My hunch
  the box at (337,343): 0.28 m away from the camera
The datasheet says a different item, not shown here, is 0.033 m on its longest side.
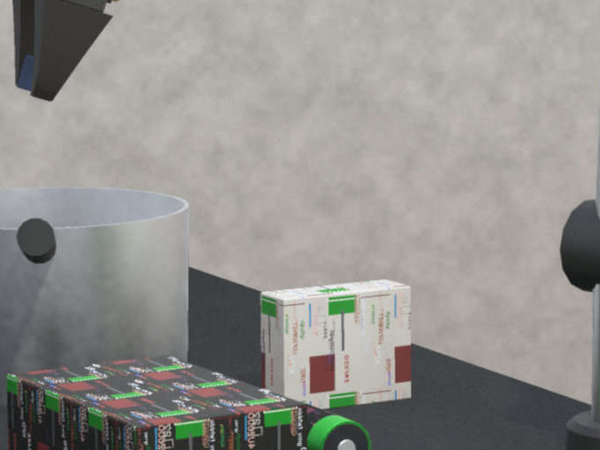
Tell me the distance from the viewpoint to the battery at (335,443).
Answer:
About 1.51 m.
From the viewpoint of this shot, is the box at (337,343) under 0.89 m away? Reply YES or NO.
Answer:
NO.
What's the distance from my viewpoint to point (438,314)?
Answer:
About 5.1 m.
